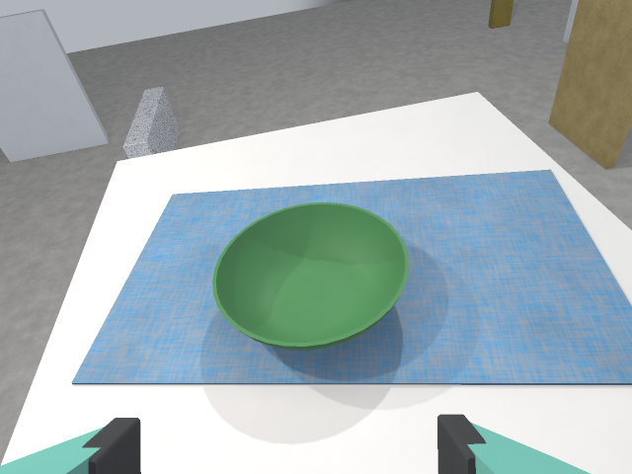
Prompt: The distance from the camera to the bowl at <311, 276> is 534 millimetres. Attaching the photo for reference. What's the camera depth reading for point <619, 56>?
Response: ~2200 millimetres

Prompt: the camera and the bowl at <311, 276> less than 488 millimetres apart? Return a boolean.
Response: false

